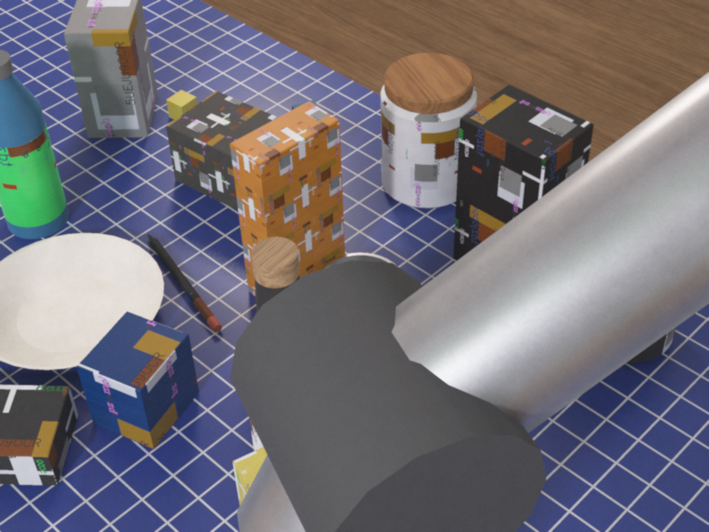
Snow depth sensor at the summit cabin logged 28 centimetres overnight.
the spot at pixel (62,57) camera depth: 131 centimetres
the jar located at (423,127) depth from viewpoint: 102.3 centimetres
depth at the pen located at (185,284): 101.4 centimetres
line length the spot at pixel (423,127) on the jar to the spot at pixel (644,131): 57.4 centimetres
